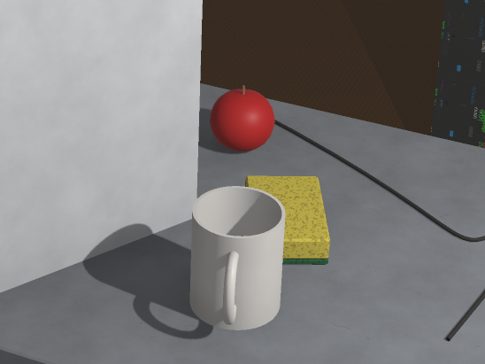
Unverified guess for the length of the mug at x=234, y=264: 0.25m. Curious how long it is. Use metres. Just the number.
0.13
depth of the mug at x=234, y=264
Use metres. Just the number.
1.38
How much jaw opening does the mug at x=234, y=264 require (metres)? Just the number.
0.08
